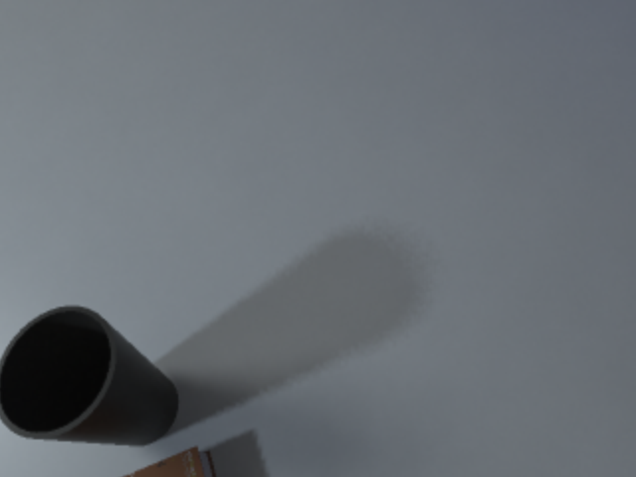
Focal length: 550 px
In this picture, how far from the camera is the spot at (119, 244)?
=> 419 mm
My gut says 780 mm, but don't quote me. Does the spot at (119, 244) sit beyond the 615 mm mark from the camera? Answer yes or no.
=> no
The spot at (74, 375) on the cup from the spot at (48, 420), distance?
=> 36 mm
